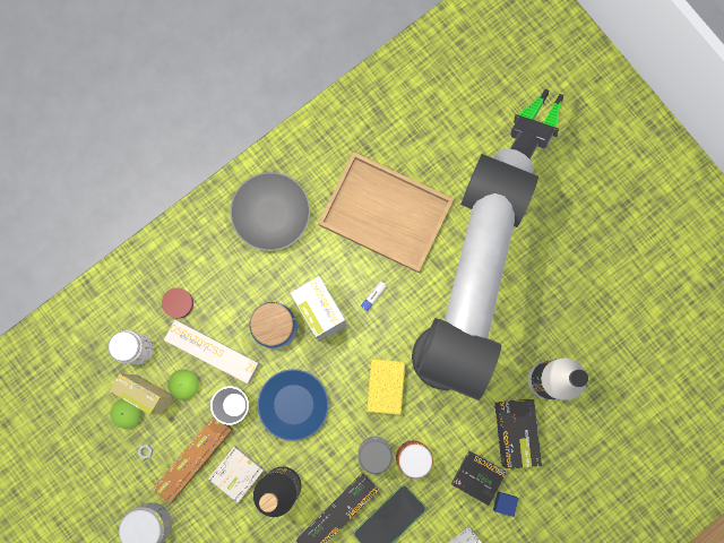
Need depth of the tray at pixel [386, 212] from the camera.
2.02 m.
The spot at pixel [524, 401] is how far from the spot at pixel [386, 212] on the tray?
0.47 m.
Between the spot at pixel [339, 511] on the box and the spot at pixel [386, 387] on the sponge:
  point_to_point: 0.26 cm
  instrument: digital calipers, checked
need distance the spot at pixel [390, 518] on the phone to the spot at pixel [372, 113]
0.83 m.
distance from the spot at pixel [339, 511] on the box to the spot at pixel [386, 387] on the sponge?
I think there's been a mix-up: it looks like 0.26 m, not 0.26 cm.
